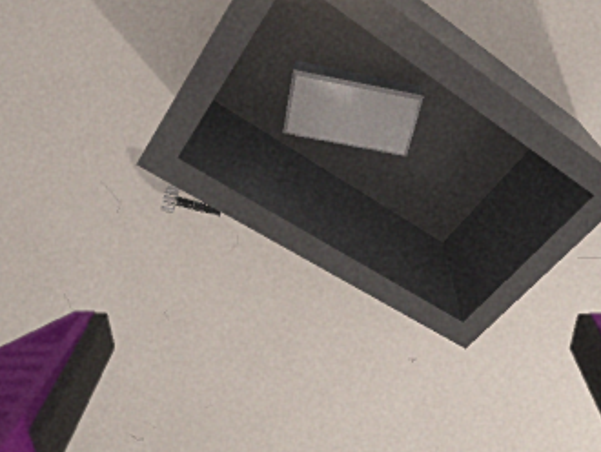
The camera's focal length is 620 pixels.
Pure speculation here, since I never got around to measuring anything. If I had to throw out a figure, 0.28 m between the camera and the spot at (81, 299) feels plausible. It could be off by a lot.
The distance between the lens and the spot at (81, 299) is 0.26 m.
